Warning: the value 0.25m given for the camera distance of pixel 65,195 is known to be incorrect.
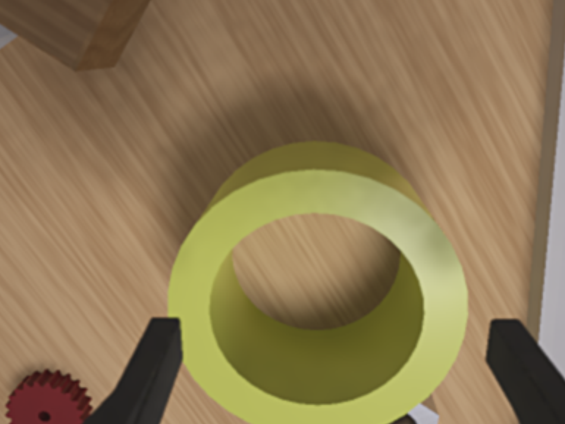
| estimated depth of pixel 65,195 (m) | 0.214 |
